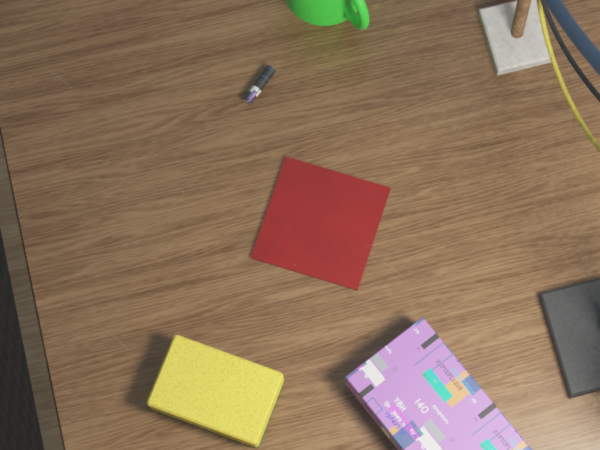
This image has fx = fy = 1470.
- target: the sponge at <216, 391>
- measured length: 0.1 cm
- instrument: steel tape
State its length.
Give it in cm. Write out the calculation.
0.1 cm can't be right, so I'll go by the picture.
Depth ≈ 137.7 cm
Edges: (160, 370), (272, 412)
Apparent size = √((272 - 160)² + (412 - 370)²) = 120 px
Real size = depth · apparent size / focal length = 137.7 · 120 / 1470 = 11.2 cm
